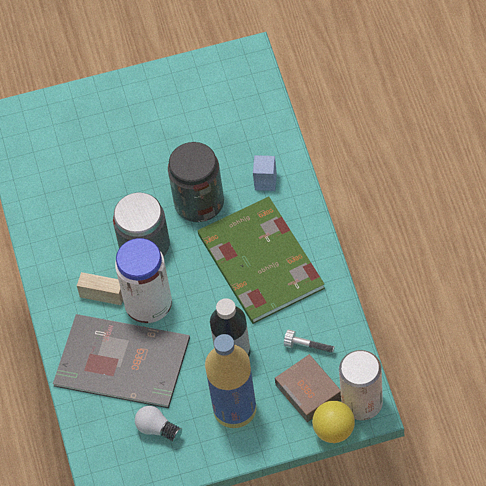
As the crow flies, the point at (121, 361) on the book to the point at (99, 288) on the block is 0.4 feet.
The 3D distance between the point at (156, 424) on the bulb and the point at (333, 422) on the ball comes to 0.9 feet.
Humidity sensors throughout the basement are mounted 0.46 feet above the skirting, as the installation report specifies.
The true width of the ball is 0.2 feet.
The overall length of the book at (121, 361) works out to 0.6 feet.
